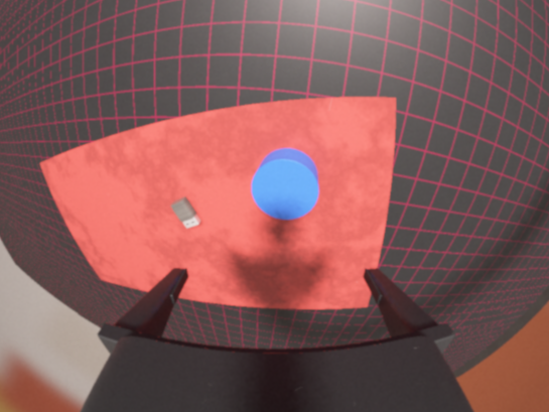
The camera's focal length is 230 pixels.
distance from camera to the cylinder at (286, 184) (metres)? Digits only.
0.166
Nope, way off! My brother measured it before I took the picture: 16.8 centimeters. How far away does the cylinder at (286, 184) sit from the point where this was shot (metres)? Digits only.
0.168
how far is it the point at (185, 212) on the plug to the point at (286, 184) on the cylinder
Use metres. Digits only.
0.109
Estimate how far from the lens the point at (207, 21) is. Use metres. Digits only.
0.134
